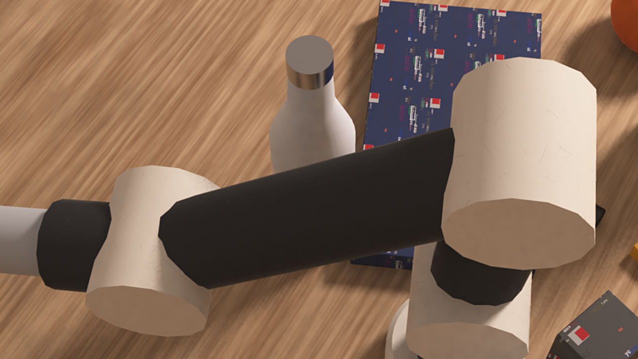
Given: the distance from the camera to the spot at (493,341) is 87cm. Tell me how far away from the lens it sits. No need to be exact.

87cm

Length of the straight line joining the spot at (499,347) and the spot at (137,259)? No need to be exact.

around 29cm

